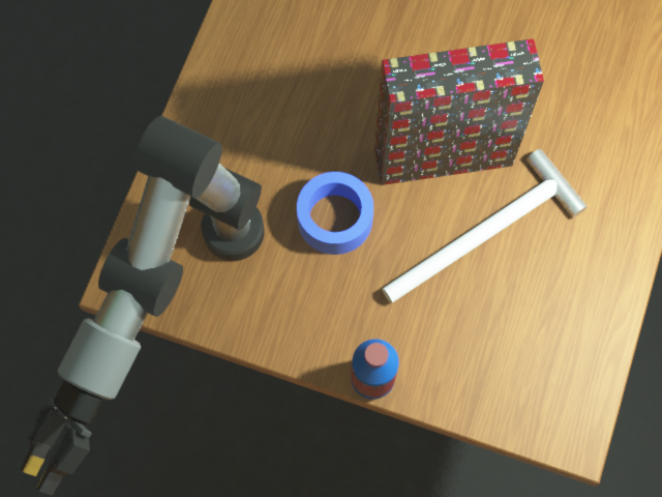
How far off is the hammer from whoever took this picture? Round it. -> 1.7 m
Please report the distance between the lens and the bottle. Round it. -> 1.5 m
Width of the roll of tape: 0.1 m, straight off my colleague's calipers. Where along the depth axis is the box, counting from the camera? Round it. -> 1.4 m
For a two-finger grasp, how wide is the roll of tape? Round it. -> 0.1 m
